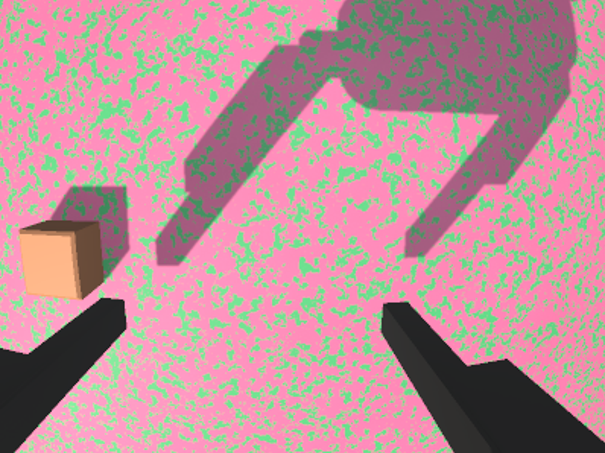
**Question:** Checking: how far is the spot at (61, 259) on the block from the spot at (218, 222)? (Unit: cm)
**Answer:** 6.3 cm

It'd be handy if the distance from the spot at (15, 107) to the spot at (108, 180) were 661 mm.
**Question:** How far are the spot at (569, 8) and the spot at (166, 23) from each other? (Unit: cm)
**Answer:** 20 cm

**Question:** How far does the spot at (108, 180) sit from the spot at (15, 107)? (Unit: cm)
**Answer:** 5.8 cm

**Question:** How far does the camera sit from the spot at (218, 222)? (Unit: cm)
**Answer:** 15.4 cm

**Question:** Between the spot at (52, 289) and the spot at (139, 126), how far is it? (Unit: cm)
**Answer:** 7.3 cm

